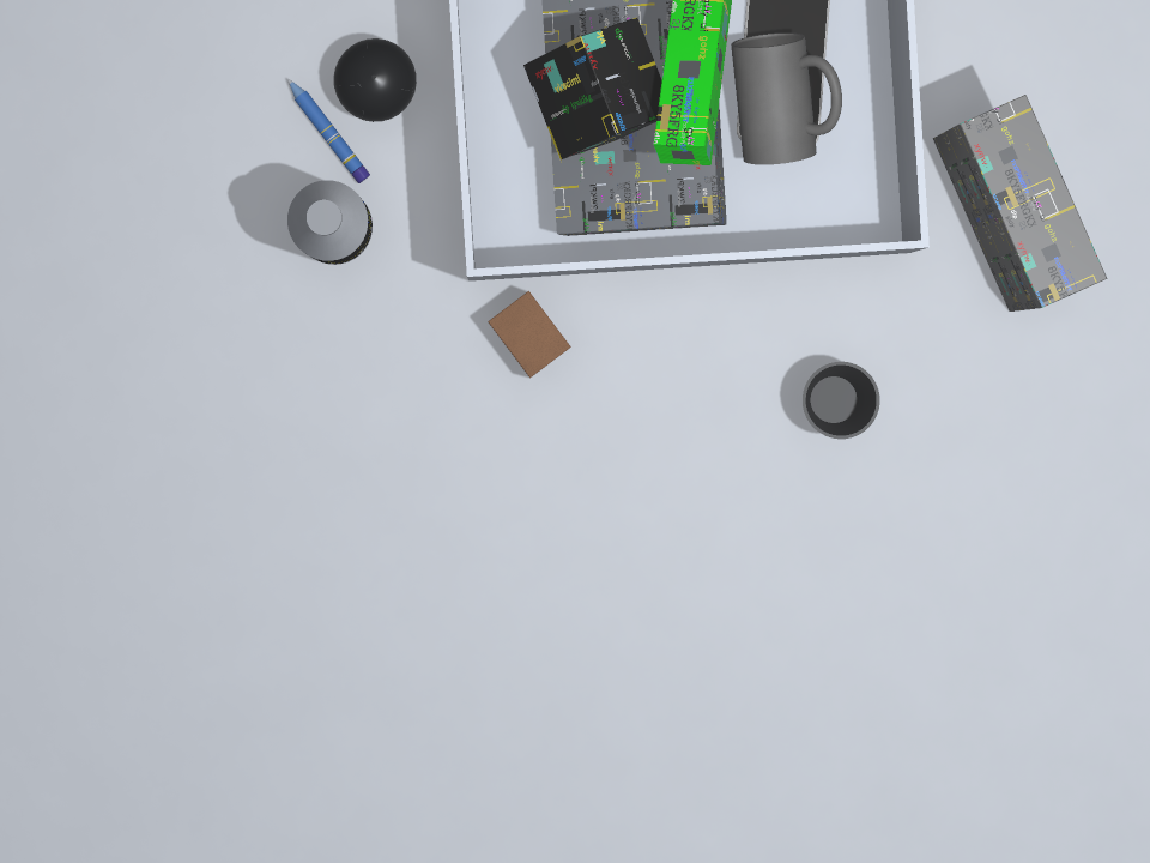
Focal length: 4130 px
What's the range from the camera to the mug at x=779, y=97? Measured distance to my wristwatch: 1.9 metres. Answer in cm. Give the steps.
Real span ~ 9.4 cm
Edges: (737, 102), (842, 91)
Span in the image = sqrt((842 - 737)**2 + (102 - 91)**2) = 106 px
Depth = focal length * real span / span in the image = 4130 * 9.4 / 106 = 366.2 cm
